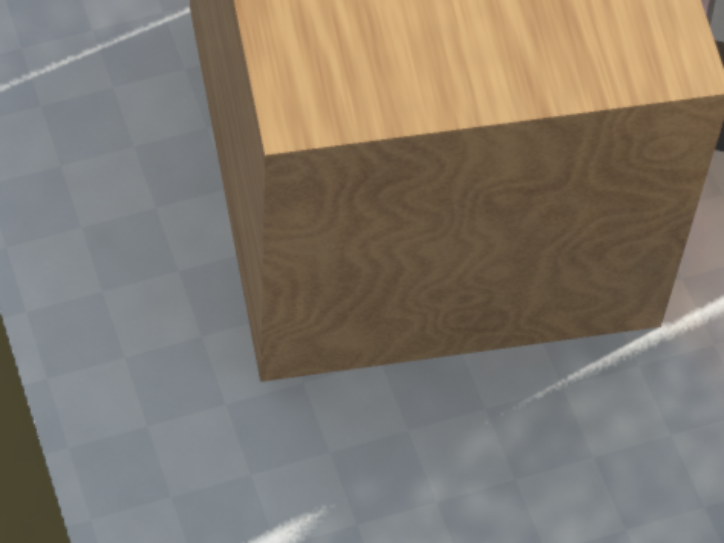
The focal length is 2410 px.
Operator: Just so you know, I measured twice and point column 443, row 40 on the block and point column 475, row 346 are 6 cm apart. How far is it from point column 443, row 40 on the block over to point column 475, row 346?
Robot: 6 cm
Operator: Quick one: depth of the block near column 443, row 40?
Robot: 31 cm
